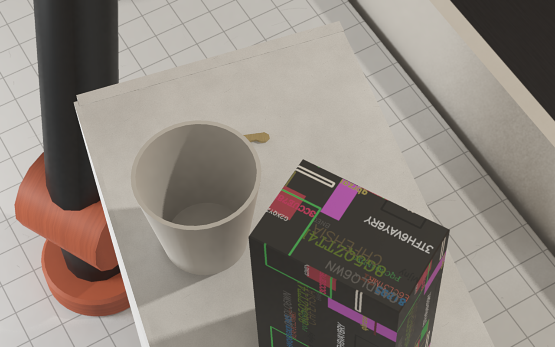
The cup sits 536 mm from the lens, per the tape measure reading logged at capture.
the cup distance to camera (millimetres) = 536
